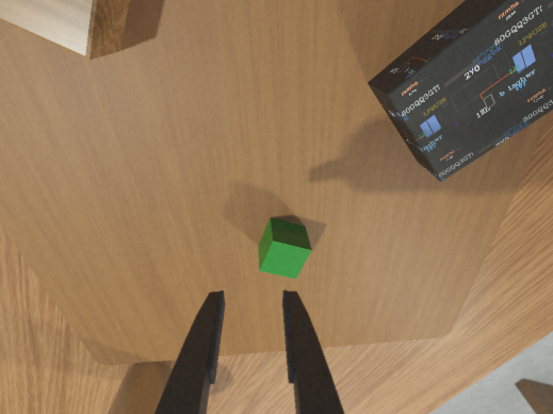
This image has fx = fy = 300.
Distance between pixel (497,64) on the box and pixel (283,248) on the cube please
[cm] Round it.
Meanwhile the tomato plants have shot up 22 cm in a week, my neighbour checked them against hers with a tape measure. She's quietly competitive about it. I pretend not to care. Approximately 16 cm
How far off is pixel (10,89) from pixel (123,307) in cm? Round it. Approximately 20 cm
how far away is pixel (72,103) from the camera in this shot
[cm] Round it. Approximately 19 cm
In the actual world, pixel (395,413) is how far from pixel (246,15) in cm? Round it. Approximately 54 cm
